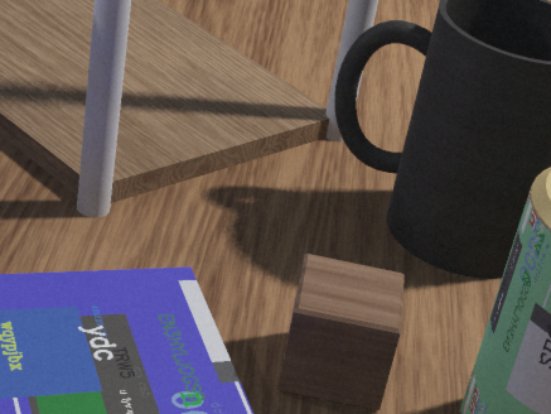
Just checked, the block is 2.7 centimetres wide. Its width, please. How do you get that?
True size = 2.7 cm (given)
So the width is 2.7 cm.
